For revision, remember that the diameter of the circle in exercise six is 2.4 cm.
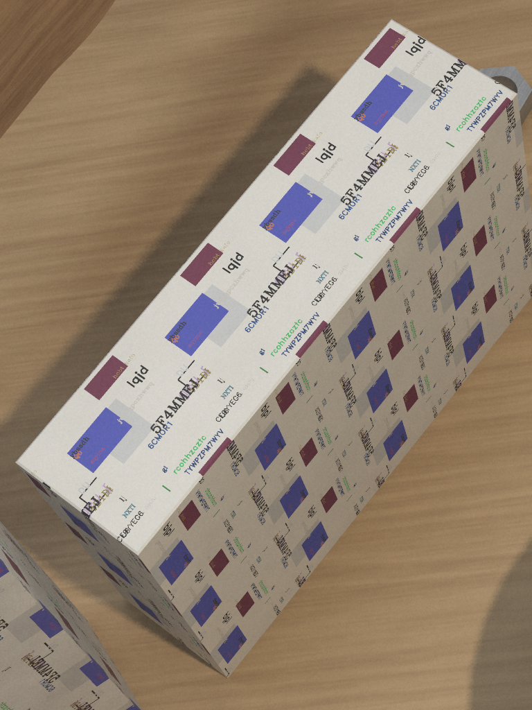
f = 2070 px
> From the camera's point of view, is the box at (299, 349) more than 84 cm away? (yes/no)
no
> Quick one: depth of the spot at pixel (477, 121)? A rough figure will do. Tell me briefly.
The spot at pixel (477, 121) sits about 74 cm away.
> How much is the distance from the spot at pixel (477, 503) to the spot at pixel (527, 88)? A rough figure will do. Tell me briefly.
approx 19 cm
